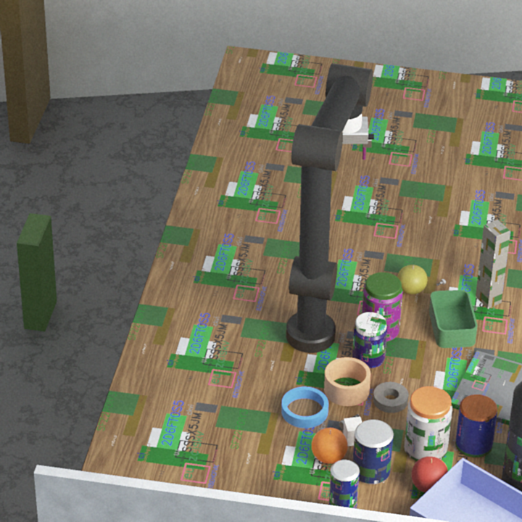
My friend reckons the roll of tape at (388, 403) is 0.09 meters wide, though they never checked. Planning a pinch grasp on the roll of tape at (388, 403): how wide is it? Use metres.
0.07 meters
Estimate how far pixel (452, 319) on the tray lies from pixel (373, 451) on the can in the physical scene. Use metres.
0.53 meters
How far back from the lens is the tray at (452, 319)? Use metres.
4.11 meters
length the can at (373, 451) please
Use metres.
0.13 meters
